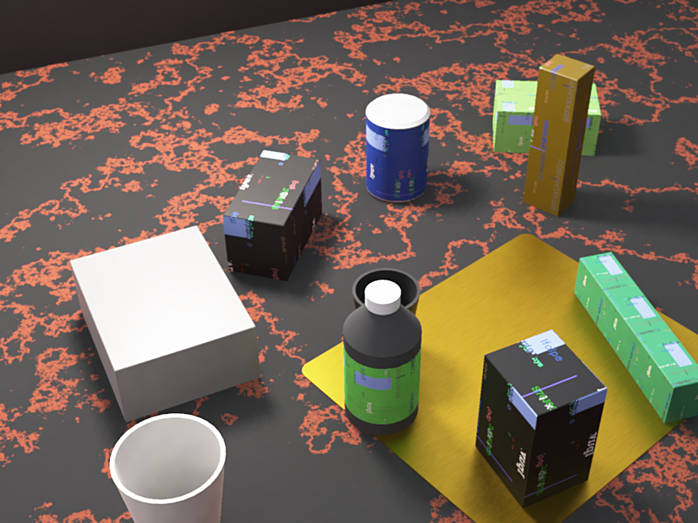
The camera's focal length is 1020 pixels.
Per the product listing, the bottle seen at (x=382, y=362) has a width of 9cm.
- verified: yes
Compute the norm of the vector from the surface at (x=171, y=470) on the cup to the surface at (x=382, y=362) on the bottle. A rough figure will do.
approx. 27cm
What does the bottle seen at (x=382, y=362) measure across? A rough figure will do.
9cm
